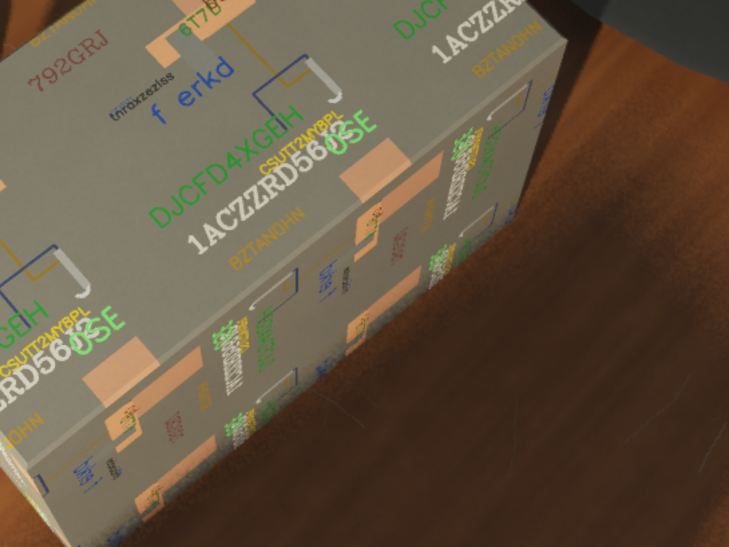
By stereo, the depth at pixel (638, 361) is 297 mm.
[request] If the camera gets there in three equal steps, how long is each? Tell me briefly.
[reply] Going by the figure you gave, it's 99 mm.
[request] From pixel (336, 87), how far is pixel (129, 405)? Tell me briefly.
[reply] Straight line: 53 mm.
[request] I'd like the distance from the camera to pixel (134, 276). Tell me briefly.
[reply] 227 mm from the camera.
